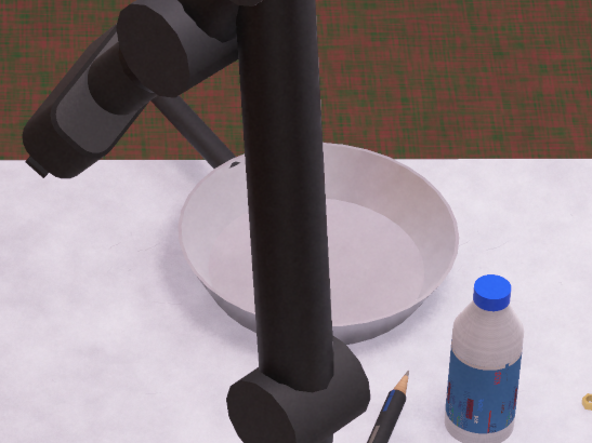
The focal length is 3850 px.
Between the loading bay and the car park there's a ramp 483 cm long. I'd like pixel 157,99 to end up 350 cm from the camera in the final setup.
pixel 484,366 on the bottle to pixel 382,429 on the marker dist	11 cm
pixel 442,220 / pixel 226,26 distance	60 cm
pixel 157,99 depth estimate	339 cm
